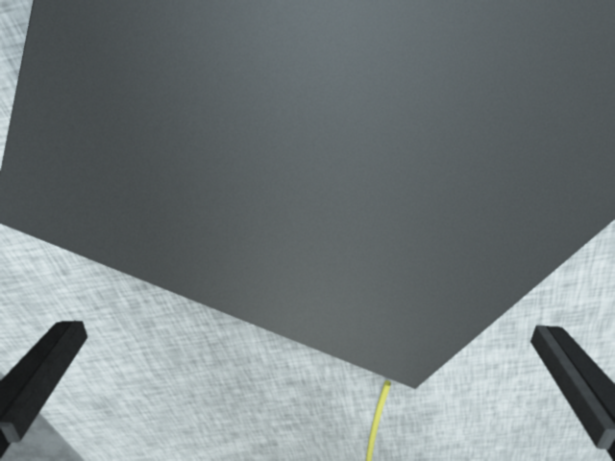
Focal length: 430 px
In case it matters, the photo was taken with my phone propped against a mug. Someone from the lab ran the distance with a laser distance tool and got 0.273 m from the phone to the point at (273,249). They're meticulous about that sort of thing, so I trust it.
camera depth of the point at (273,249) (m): 0.273
